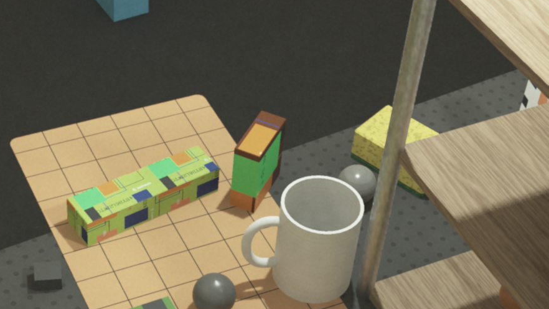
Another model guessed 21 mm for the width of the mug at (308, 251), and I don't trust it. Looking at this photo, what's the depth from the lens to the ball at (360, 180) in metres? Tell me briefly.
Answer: Roughly 1.266m from the viewpoint.
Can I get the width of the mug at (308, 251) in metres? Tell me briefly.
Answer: Close to 0.123m.
